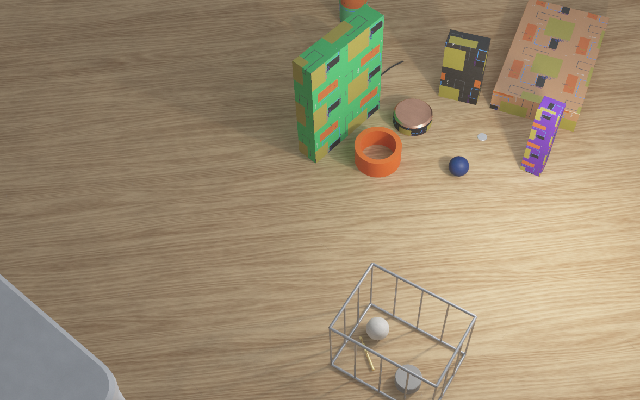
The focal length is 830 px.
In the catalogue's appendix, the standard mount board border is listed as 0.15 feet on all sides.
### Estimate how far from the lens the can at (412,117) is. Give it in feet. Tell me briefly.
Roughly 5.9 feet.

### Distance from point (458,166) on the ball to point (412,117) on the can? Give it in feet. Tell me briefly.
About 0.5 feet, straight-line.

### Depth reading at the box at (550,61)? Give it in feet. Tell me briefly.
The depth is 6 feet.

